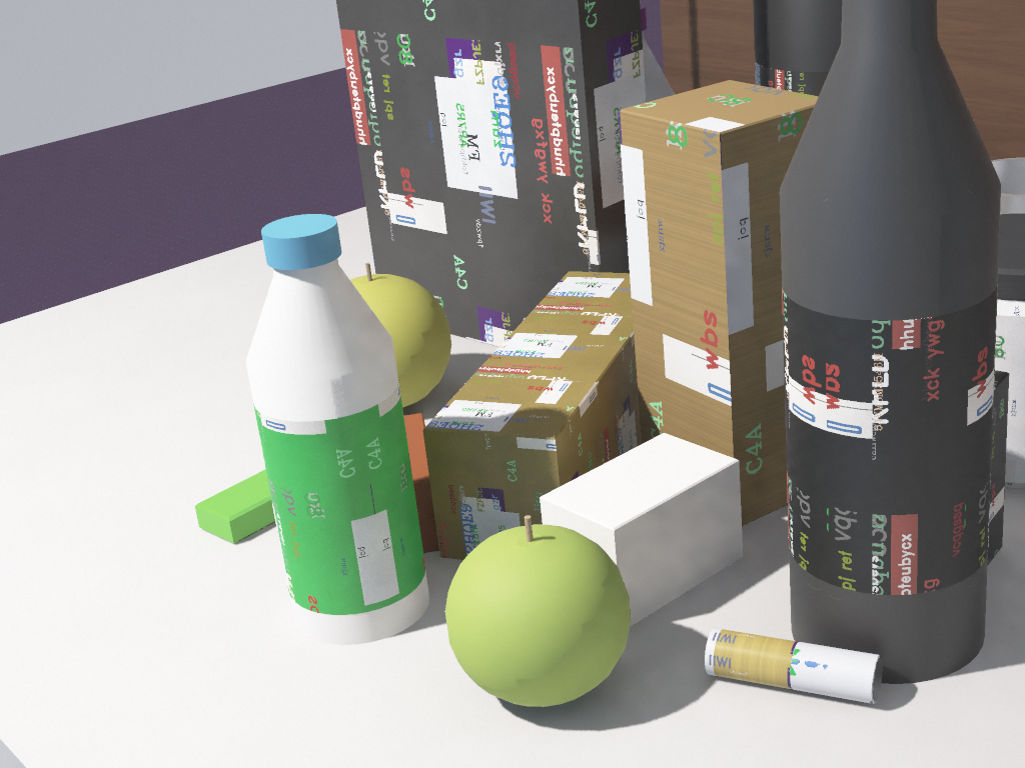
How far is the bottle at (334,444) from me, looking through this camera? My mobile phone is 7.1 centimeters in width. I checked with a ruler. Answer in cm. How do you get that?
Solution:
Real span ≈ 5.9 cm
Edge pixels: (260, 439), (404, 418)
Apparent span = √((404 - 260)² + (439 - 418)²) = 146 px
Focal length ≈ 1480 px
Distance from the camera = focal length × real span / apparent span = 1480 × 5.9 / 146 = 59.8 cm
